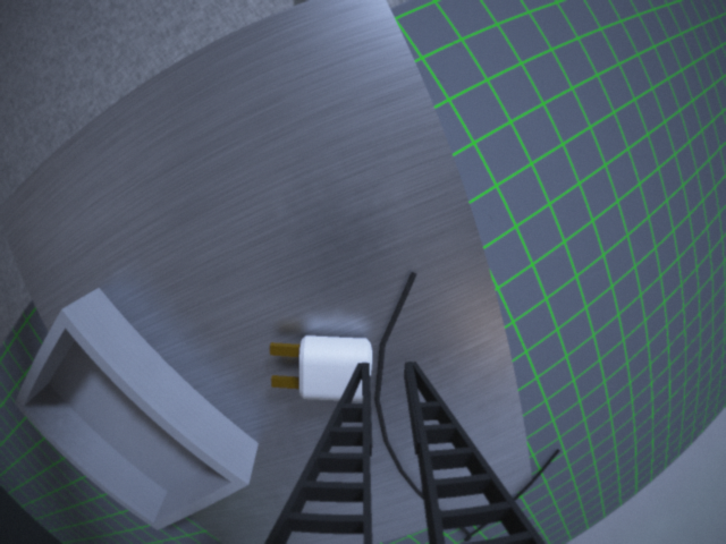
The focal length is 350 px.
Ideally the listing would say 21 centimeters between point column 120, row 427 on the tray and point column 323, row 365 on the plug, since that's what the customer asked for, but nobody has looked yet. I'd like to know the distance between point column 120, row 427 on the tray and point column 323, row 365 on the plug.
Approx. 18.6 centimeters
